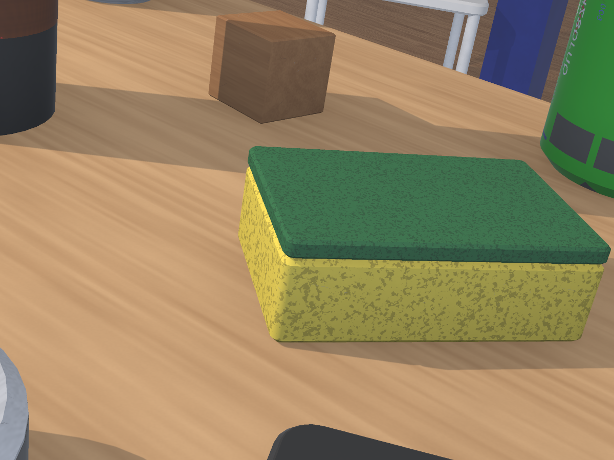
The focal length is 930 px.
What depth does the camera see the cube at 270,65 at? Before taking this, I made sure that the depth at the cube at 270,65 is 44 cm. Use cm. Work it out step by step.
Distance ≈ 44.0 cm, as given
Answer: 44.0 cm
